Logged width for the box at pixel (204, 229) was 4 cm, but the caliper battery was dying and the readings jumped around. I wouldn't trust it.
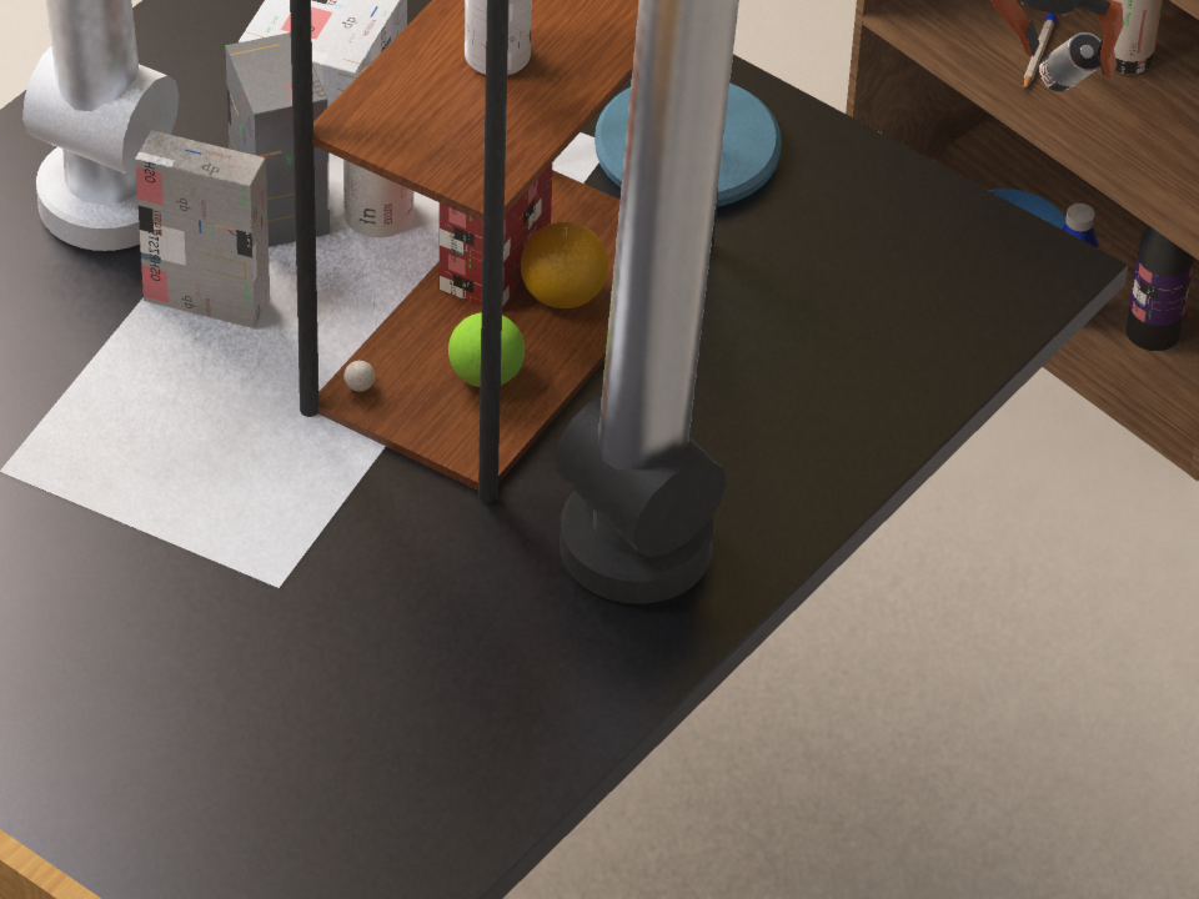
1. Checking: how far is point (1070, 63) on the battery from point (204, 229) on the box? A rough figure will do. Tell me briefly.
About 74 cm apart.
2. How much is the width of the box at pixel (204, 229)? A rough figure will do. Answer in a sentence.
My estimate is 11 cm.
